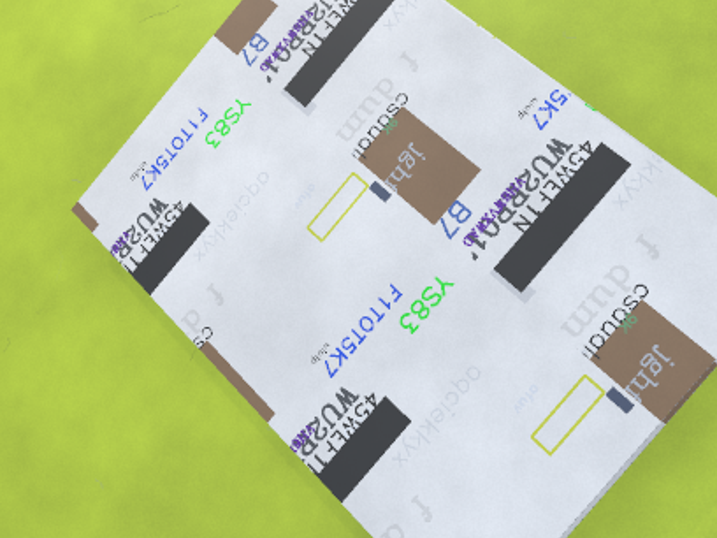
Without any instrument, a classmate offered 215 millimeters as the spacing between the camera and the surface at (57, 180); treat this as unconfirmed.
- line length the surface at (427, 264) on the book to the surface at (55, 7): 237 millimeters.
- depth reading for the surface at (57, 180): 427 millimeters.
